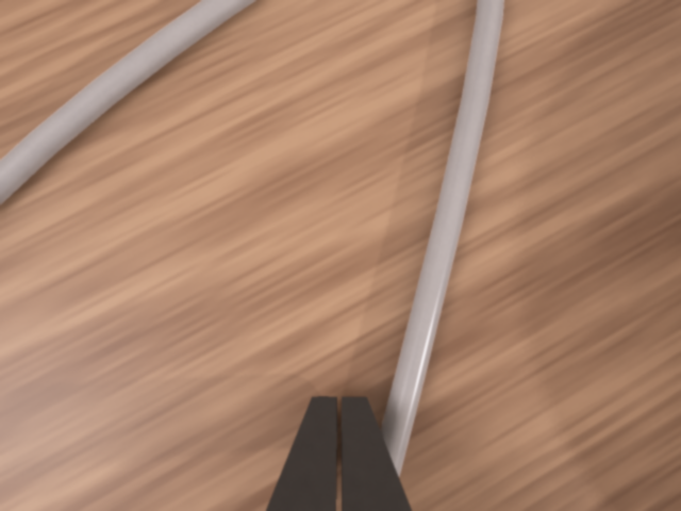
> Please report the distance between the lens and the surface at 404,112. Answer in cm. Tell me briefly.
Somewhere near 12.1 cm.
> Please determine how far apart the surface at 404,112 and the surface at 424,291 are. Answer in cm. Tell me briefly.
approx 4.1 cm
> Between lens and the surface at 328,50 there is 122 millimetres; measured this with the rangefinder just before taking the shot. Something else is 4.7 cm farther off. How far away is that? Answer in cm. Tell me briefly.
That would be 16.9 cm.
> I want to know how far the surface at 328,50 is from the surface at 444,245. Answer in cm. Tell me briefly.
Straight line: 5.2 cm.
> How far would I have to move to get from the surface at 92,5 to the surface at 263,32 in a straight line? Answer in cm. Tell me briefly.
3.9 cm
